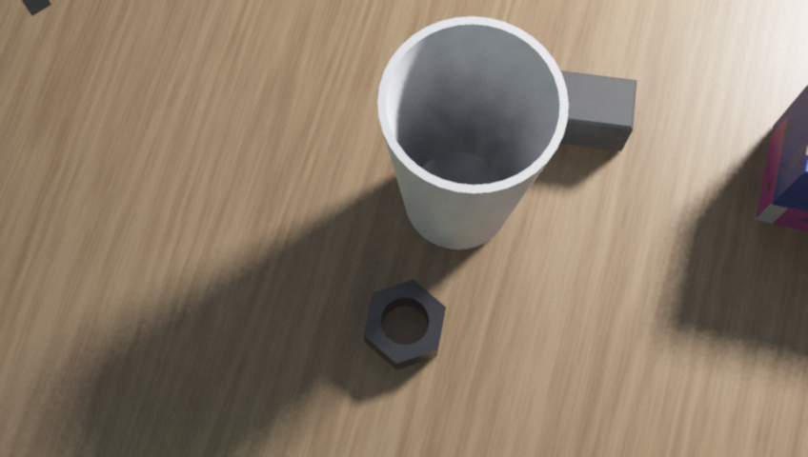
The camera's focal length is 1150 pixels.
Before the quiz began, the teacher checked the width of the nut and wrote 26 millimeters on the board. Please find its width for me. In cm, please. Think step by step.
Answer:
Actual size: about 2.6 cm (as stated)
There's nothing to calculate: the width is 2.6 cm.
